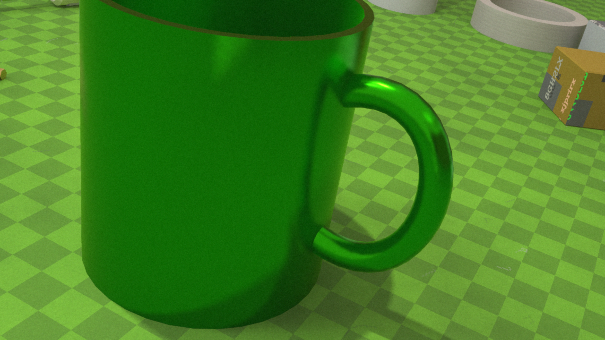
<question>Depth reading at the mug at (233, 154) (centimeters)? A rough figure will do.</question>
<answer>17</answer>
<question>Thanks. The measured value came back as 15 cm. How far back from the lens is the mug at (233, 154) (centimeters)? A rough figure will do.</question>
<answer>15</answer>
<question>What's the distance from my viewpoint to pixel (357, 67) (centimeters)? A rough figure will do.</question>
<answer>16</answer>
